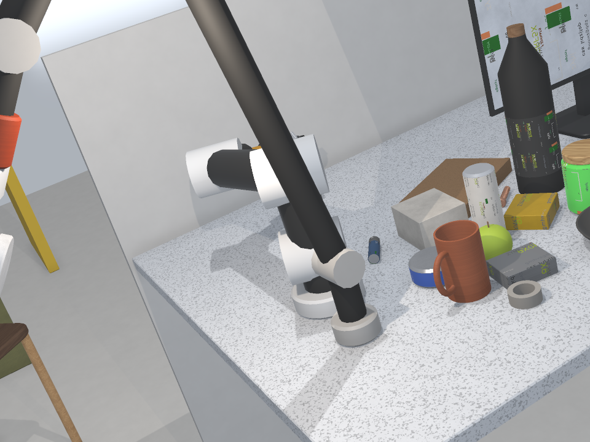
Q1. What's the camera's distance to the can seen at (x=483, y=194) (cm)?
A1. 126.5 cm.

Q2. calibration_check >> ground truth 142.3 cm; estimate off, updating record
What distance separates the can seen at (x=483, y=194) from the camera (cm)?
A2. That's 142.3 cm.

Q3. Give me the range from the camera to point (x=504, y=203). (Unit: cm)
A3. The camera is 159 cm from point (x=504, y=203).

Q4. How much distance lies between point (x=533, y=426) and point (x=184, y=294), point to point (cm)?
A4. It comes to 117.3 cm.

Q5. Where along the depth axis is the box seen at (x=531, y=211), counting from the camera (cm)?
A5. The camera is 147.9 cm from the box seen at (x=531, y=211).

